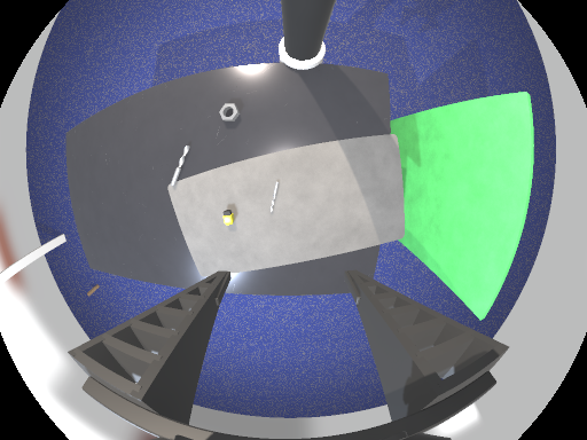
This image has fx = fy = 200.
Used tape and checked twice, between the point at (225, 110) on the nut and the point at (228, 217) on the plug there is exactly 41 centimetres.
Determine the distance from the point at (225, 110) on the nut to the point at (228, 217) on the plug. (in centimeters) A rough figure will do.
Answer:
41
